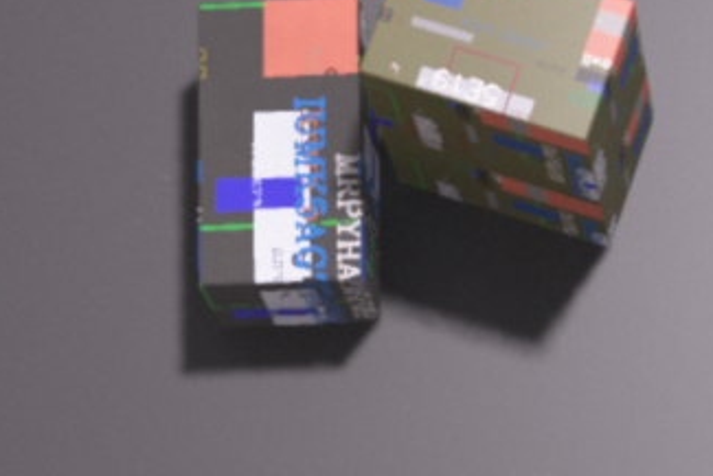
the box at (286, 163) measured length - 0.13m
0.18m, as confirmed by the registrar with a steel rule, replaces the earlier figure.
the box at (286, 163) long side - 0.18m
